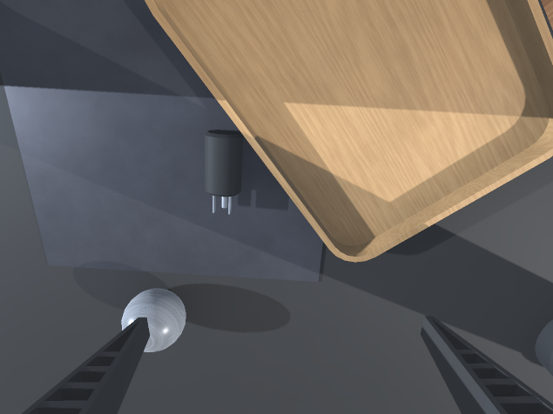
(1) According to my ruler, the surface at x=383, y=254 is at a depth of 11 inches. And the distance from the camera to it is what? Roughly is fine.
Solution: In camera coordinates, the surface at x=383, y=254 has a depth of 11 inches.
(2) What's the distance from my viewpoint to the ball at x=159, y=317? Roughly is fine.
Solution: The camera sees the ball at x=159, y=317 at a depth of 10 inches.
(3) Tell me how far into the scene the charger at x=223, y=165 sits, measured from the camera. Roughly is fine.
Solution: Seen from the camera, the charger at x=223, y=165 lies at a depth of 9 inches.
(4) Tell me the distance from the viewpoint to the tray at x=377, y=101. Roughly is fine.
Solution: Seen from the camera, the tray at x=377, y=101 lies at a depth of 9 inches.
